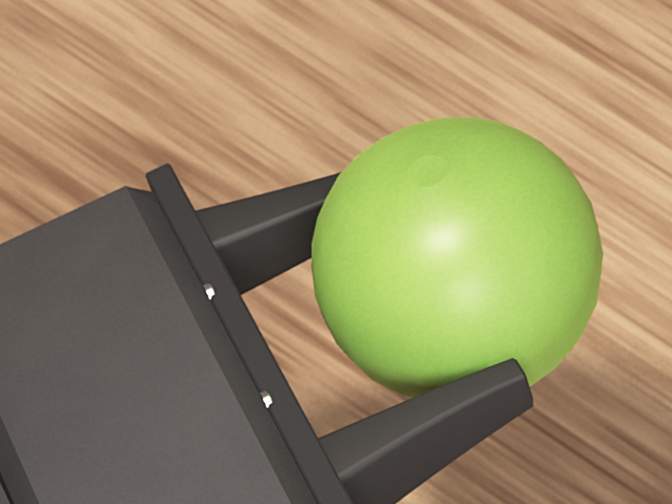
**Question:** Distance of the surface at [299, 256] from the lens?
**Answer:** Approximately 69.4 cm.

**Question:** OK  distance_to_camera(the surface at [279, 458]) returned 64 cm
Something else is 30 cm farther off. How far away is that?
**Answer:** 94 cm.

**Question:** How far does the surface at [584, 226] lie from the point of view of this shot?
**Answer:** Approximately 65.7 cm.

